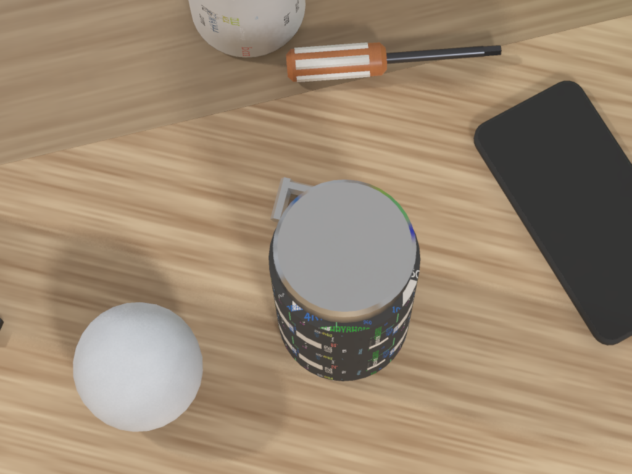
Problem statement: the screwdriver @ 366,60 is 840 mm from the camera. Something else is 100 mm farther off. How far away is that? 940 mm.
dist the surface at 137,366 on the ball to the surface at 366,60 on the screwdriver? 221 mm.
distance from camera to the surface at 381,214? 687 mm.
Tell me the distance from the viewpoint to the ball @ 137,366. 745 mm.
